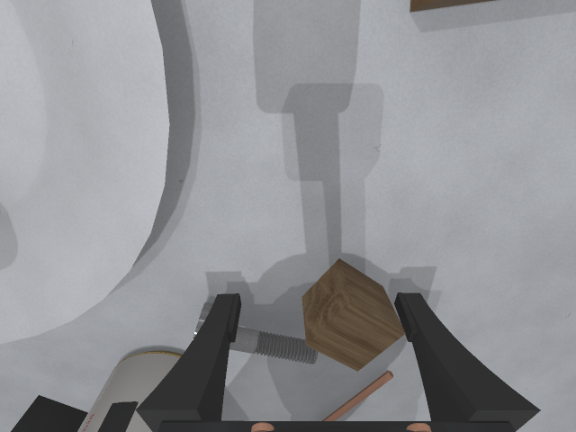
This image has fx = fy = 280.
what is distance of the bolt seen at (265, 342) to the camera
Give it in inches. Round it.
Measured from the camera, the bolt seen at (265, 342) is 5 inches away.

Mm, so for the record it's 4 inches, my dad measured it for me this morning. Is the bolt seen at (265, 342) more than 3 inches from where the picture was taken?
yes

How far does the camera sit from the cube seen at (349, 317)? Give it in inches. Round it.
In camera coordinates, the cube seen at (349, 317) has a depth of 3 inches.

